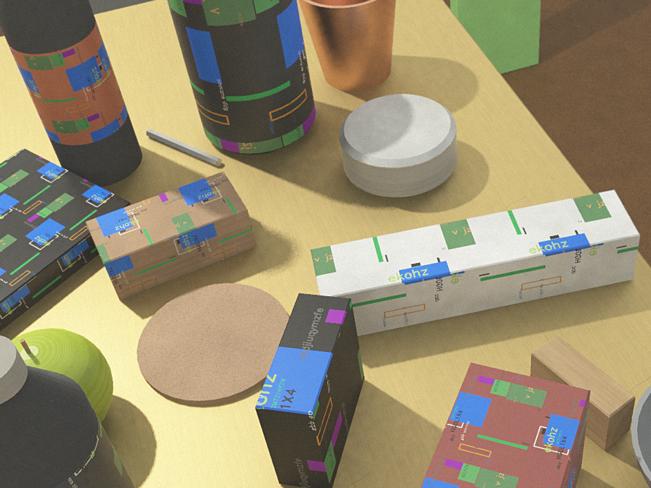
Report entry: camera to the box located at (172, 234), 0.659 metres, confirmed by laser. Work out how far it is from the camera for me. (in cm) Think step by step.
Depth ≈ 65.9 cm (given)
There's nothing to calculate: the depth is 65.9 cm.
